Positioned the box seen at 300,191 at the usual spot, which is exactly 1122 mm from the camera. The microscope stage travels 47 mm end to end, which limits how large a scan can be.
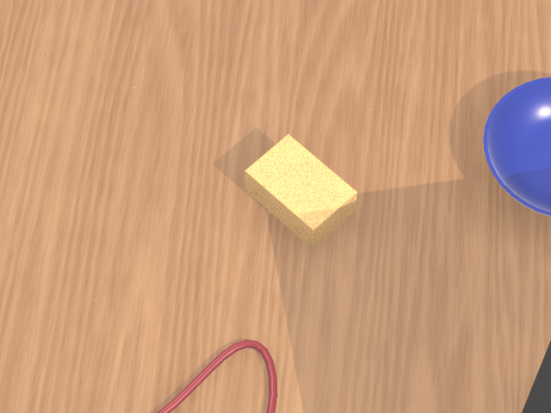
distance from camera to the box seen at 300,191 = 1122 mm.
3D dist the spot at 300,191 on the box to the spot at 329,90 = 119 mm.
